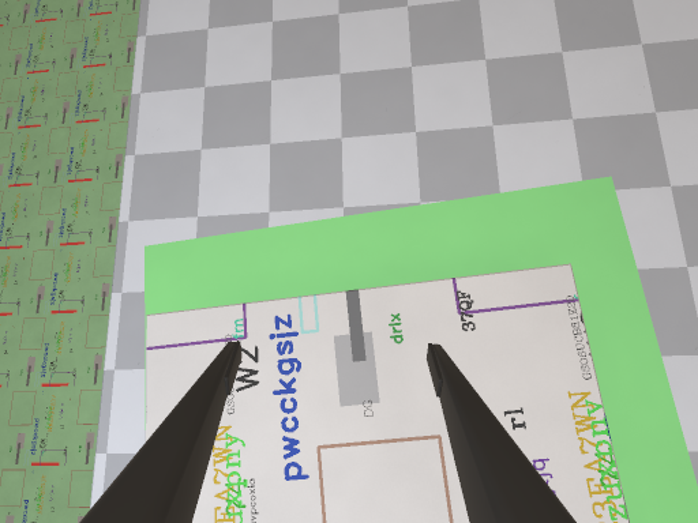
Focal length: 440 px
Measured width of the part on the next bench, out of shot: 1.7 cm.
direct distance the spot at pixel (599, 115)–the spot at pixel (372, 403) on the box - 23.7 cm
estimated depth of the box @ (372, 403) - 20.1 cm
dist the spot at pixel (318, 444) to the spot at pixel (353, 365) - 3.8 cm
